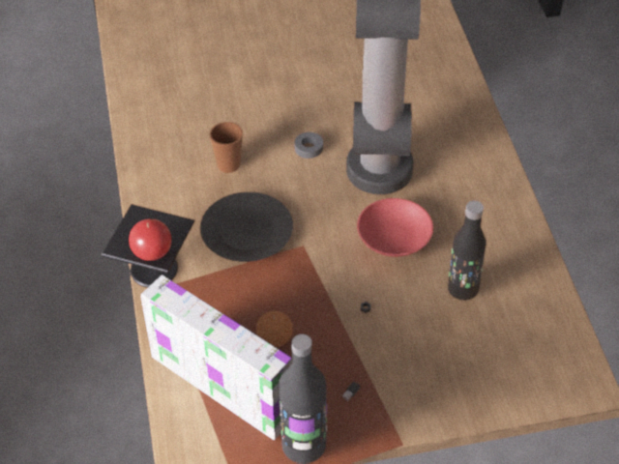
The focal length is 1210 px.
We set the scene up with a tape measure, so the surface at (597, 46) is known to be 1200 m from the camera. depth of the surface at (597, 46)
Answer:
1200 m can't be right. It looks like about 4.2 m.
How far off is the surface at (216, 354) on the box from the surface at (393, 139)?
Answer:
They're about 0.6 m apart.
